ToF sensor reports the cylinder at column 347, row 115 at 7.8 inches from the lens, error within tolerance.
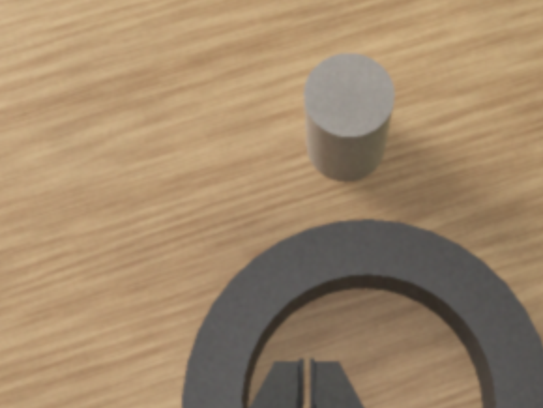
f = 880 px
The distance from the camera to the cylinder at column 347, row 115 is 7.8 inches.
